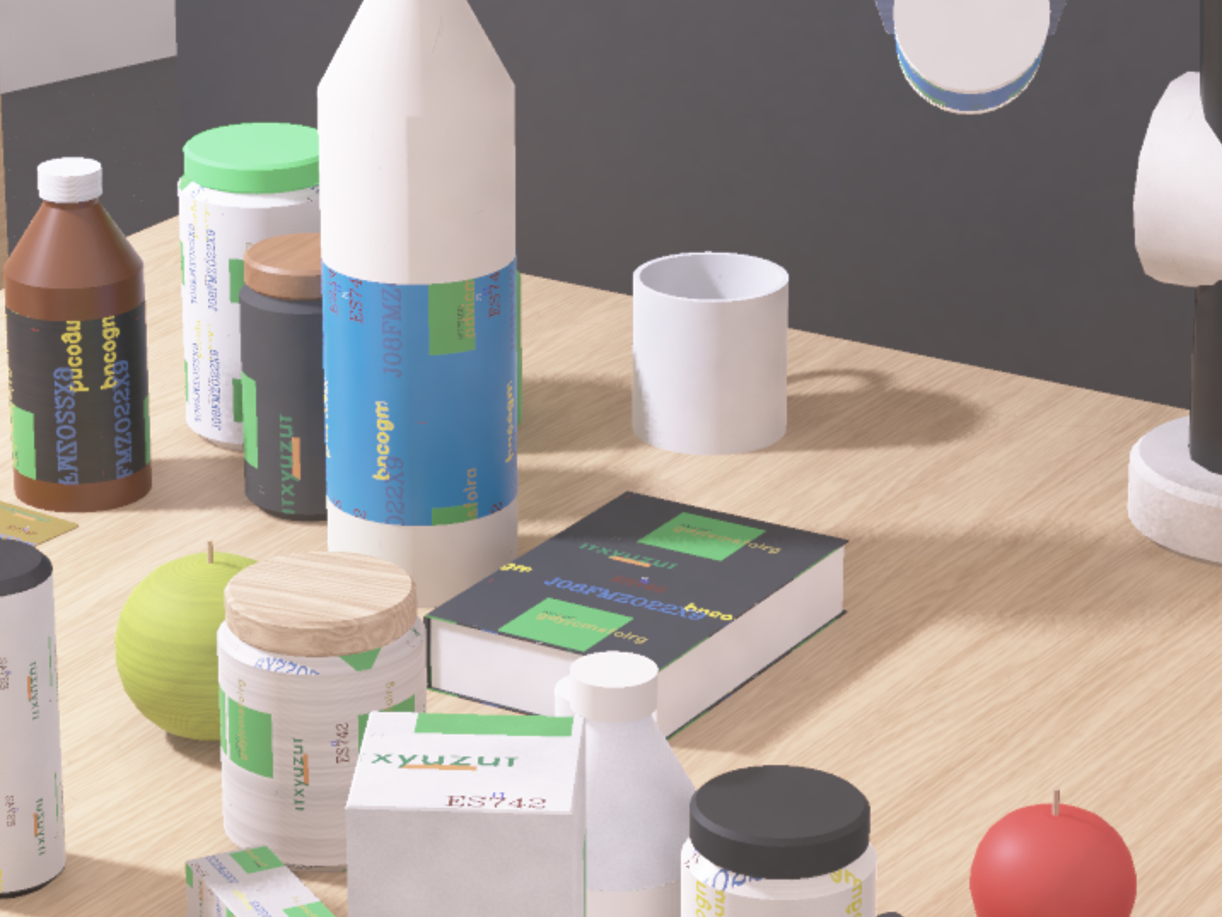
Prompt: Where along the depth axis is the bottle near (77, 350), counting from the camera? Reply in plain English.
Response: The z-distance from the camera to the bottle near (77, 350) is 2.02 m.

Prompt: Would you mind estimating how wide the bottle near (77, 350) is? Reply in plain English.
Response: For the bottle near (77, 350), the width is 0.07 m.

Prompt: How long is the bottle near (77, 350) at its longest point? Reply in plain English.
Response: The span of the bottle near (77, 350) along its longest direction is 0.17 m.

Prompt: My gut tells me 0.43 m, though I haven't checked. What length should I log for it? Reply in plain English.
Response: The span of the bottle near (77, 350) along its longest direction is 0.17 m.

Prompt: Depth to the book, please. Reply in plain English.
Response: The book is at a depth of 1.84 m.

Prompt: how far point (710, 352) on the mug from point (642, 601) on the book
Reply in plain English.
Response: As the crow flies, point (710, 352) on the mug to point (642, 601) on the book is 0.27 m.

